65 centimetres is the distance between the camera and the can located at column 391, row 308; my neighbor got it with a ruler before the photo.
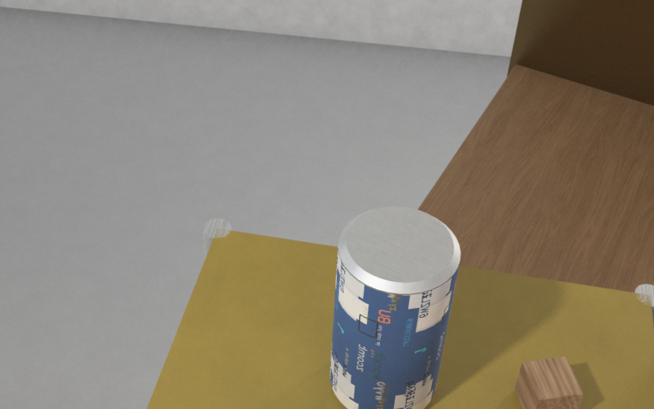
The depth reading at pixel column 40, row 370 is 294.7 centimetres.
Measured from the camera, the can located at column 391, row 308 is 65 centimetres away.
